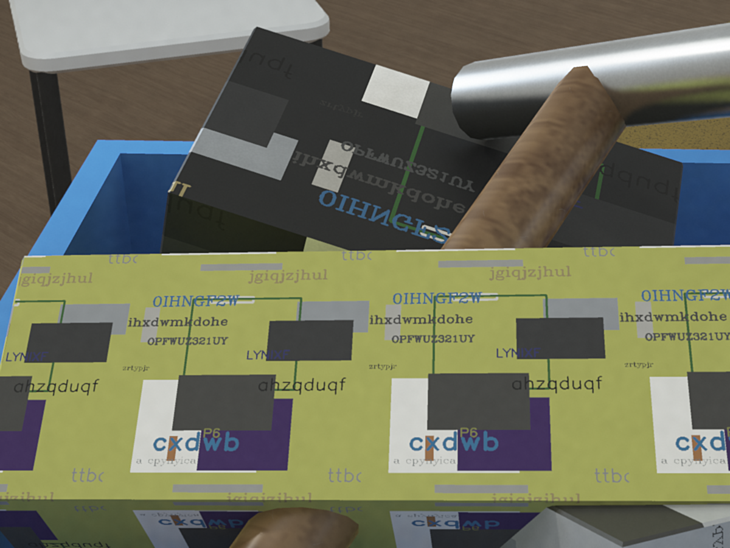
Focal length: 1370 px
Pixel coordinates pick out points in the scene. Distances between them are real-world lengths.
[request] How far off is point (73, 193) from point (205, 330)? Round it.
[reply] 7 inches
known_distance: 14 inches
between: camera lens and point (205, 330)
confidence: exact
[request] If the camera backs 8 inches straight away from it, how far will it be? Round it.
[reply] 22 inches
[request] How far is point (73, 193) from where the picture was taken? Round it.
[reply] 20 inches
